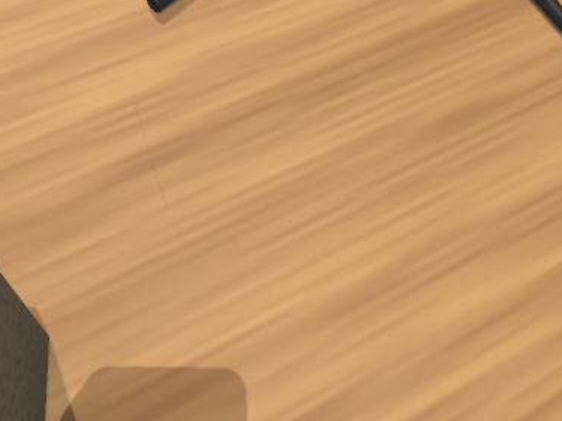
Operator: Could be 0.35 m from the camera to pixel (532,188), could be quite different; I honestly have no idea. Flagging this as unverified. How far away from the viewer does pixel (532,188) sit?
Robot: 0.207 m
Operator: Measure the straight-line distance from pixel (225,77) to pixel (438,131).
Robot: 0.066 m
